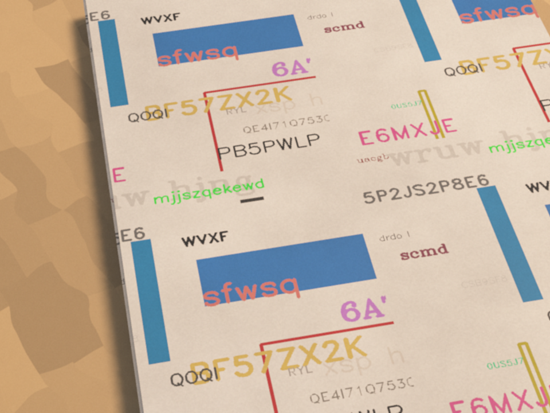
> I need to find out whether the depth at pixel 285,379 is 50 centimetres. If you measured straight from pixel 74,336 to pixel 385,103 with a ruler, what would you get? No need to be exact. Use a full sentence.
The distance from pixel 74,336 to pixel 385,103 is 14 centimetres.
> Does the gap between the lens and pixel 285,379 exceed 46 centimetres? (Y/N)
N
